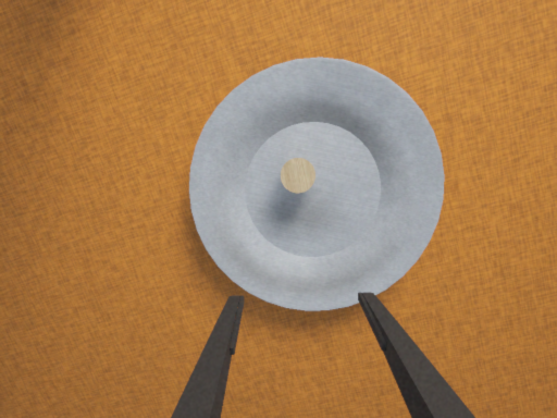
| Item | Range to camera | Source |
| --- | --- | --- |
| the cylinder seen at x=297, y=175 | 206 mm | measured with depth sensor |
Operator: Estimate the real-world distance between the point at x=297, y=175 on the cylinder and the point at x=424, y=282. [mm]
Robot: Around 157 mm.
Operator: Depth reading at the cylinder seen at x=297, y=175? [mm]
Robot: 206 mm.
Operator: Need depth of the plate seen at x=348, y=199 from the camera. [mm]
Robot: Around 227 mm.
